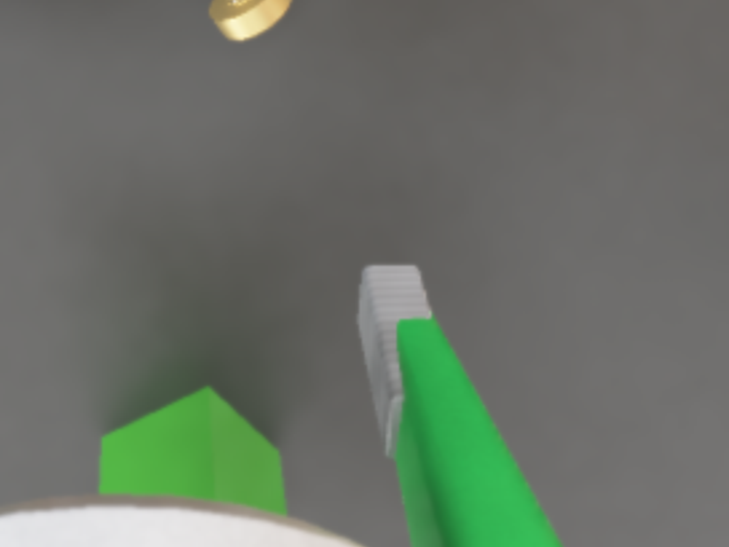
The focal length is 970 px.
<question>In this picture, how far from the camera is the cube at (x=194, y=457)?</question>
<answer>The depth of the cube at (x=194, y=457) is 30.8 cm.</answer>
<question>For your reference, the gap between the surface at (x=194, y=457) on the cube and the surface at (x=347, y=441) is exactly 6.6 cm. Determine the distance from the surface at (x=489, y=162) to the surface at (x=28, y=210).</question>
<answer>A straight line from the surface at (x=489, y=162) to the surface at (x=28, y=210) would be 12.9 cm long.</answer>
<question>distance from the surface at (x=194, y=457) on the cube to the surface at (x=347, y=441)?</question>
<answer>From the surface at (x=194, y=457) on the cube to the surface at (x=347, y=441) it is 6.6 cm.</answer>
